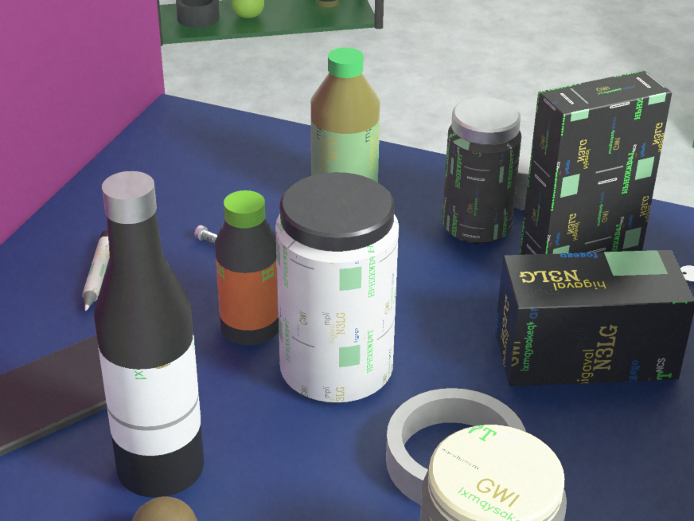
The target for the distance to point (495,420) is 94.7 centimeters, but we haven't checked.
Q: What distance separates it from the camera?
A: about 86.9 centimeters
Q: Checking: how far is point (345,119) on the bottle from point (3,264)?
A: about 31.2 centimeters
